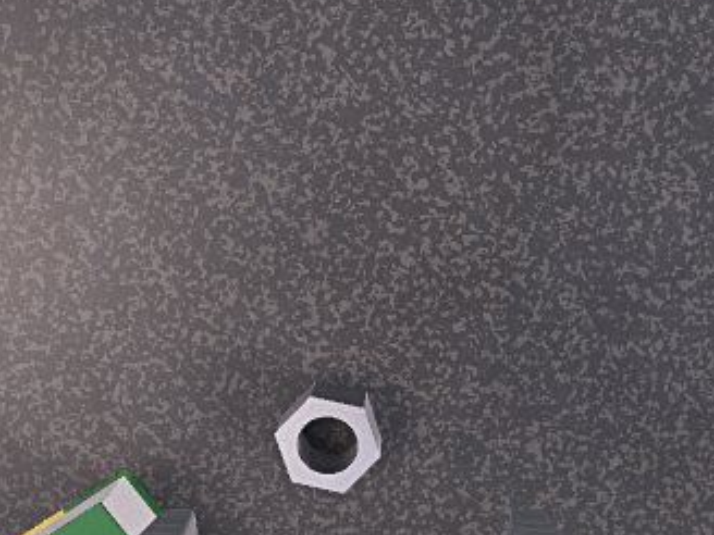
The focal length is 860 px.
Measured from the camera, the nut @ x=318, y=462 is 24.1 cm away.
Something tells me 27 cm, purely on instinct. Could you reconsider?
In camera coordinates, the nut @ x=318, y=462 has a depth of 24.1 cm.
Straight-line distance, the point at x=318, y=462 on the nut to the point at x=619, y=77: 13.2 cm.
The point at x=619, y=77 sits 22.3 cm from the camera.
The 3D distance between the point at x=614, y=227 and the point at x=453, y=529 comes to 9.9 cm.
